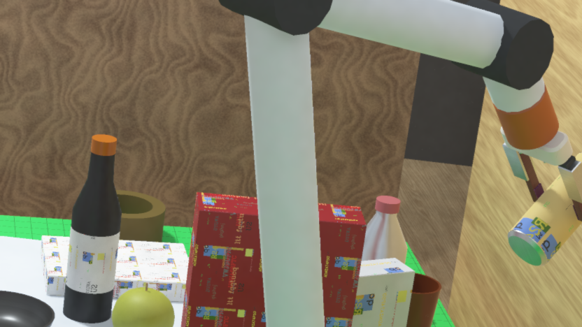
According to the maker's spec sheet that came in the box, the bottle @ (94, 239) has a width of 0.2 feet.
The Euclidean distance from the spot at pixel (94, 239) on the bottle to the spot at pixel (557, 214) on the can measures 2 feet.
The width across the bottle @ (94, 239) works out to 0.2 feet.
